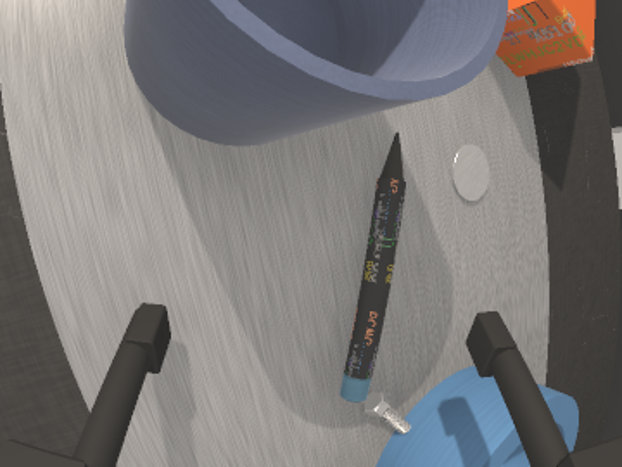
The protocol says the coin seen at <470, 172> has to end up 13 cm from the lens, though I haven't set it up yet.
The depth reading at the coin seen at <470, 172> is 17.1 cm.
